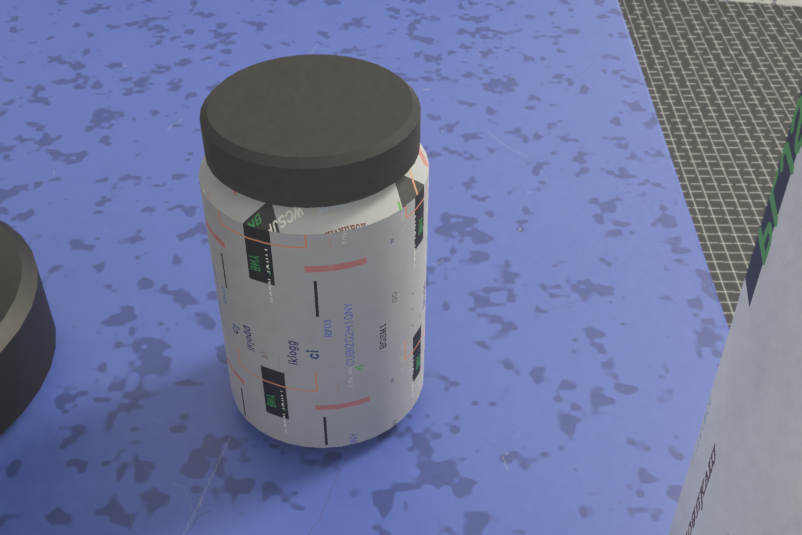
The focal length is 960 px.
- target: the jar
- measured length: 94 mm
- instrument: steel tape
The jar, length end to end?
94 mm.
